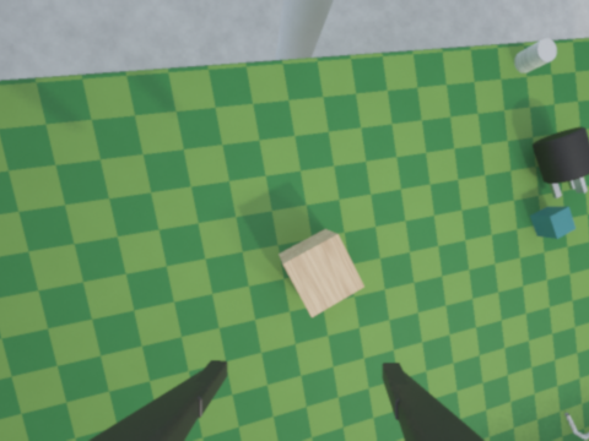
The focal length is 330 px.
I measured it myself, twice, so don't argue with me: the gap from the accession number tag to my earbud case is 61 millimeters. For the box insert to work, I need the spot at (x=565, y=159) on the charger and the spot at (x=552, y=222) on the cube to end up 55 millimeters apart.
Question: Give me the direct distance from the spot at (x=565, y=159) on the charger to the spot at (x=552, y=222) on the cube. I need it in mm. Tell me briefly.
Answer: About 60 millimeters.

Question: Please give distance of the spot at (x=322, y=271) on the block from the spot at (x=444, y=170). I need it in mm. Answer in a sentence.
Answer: They're about 161 millimeters apart.

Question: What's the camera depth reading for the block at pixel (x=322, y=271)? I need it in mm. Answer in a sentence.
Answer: It's roughly 247 millimeters from the lens.

